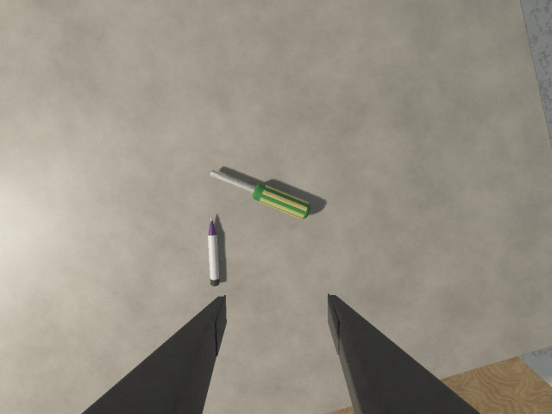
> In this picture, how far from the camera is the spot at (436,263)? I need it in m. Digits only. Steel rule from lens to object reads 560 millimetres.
0.56
